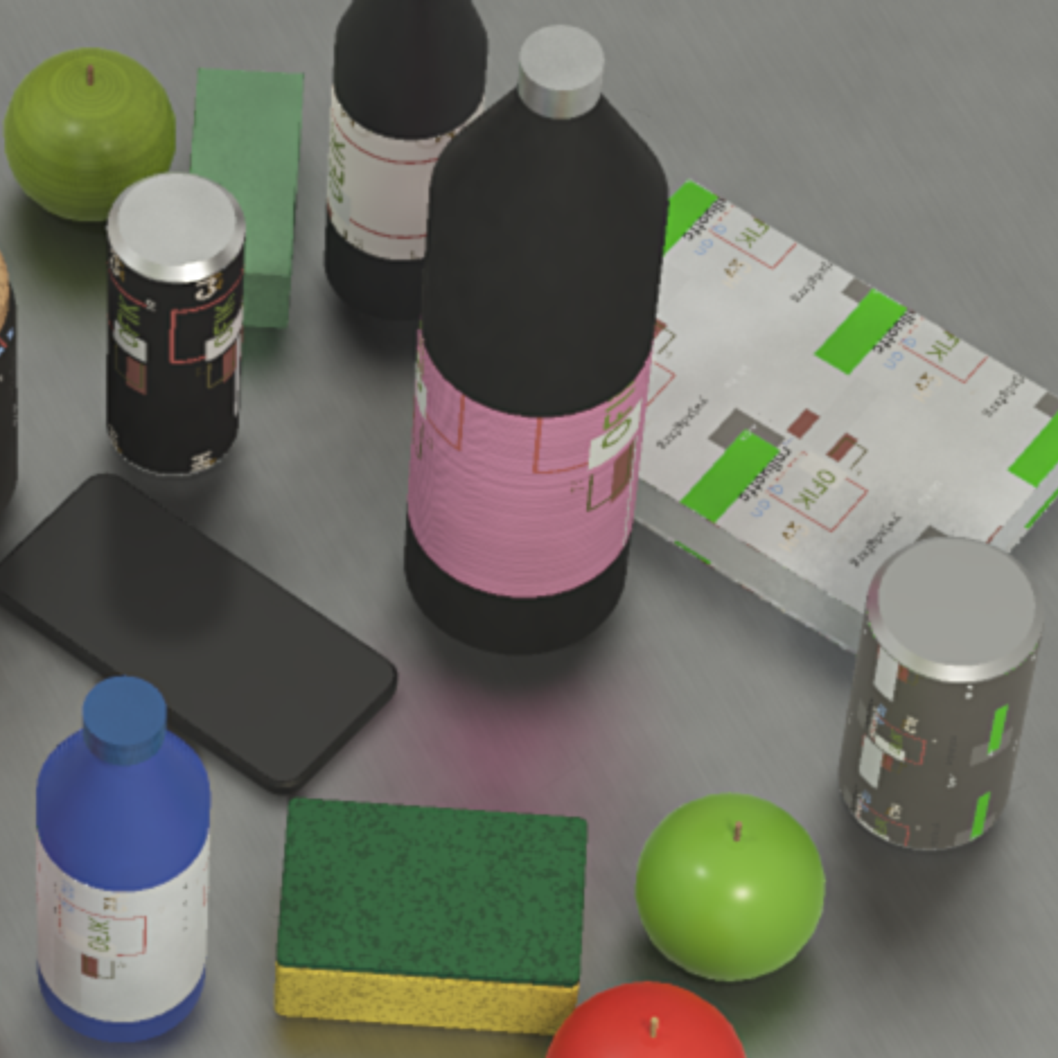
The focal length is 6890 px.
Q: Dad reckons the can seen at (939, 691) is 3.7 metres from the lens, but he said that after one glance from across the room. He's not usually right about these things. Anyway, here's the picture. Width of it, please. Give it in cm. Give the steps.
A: Distance: about 256.8 cm
Edges: (853, 675), (1025, 710)
Size in the image = sqrt((1025 - 853)^2 + (710 - 675)^2) = 176 px
Real size = distance * size in the image / focal length = 256.8 * 176 / 6890 = 6.6 cm
